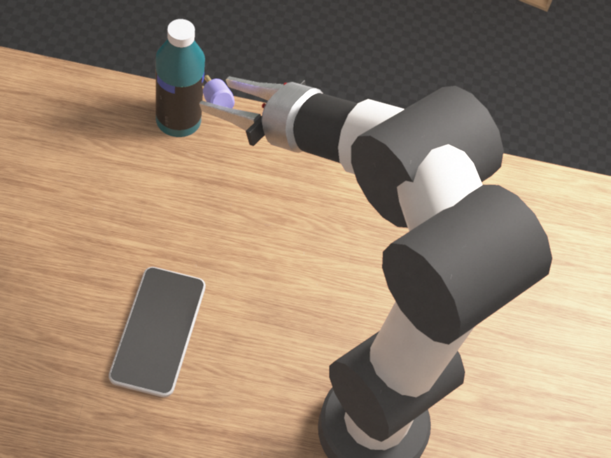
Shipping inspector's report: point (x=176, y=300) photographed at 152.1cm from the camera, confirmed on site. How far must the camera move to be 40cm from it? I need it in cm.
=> 112.1cm.
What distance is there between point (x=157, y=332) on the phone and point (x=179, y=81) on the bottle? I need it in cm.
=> 34.6cm.
